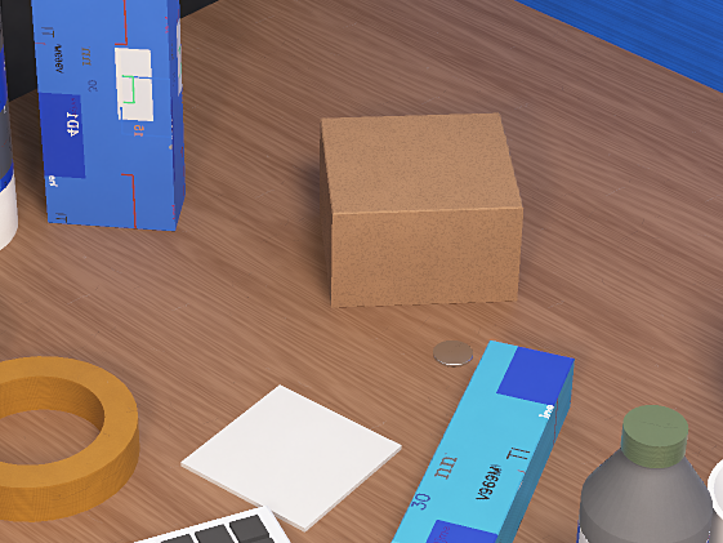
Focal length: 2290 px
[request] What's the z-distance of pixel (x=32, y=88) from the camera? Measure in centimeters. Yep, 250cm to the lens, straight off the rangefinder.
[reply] 250
